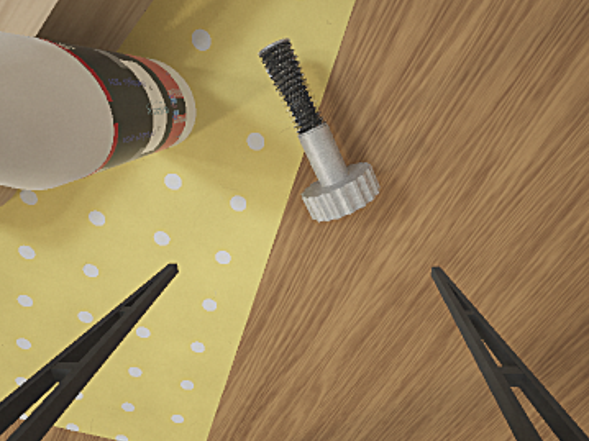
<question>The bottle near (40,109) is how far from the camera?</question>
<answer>~0.115 meters</answer>
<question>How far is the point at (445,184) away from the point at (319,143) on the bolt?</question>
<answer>~0.101 meters</answer>
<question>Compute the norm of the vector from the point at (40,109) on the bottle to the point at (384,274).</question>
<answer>~0.22 meters</answer>
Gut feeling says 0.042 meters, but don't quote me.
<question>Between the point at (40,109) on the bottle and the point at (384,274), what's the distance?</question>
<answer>~0.22 meters</answer>
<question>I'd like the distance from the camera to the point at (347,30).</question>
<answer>~0.19 meters</answer>
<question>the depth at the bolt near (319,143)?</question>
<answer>~0.184 meters</answer>
